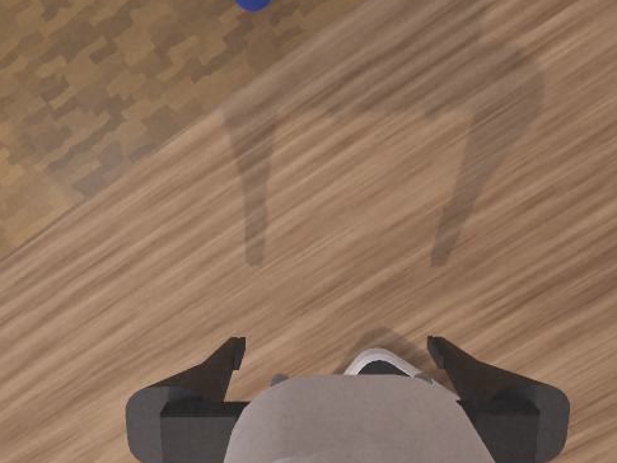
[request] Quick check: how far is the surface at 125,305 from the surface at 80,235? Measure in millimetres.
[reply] About 34 millimetres.
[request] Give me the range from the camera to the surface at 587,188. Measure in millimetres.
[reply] About 159 millimetres.
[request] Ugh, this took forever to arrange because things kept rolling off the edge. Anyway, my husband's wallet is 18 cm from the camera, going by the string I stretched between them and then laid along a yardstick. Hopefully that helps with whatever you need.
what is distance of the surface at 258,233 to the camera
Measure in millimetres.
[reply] About 164 millimetres.
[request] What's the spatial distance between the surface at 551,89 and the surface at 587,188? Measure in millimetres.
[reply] About 42 millimetres.
